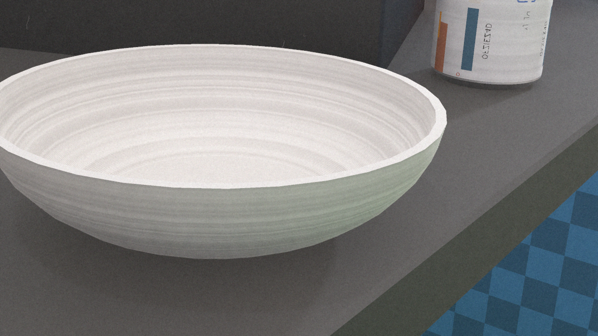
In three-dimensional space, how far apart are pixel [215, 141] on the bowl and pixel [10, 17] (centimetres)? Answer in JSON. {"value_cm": 18.3}
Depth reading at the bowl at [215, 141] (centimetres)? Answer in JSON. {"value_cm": 29}
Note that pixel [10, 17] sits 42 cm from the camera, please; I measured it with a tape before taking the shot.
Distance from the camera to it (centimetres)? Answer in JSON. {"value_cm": 42}
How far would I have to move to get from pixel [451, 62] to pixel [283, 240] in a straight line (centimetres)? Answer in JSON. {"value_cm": 21.5}
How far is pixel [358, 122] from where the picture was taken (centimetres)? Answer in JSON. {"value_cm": 28.1}
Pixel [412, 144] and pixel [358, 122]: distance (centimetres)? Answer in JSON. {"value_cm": 3.4}
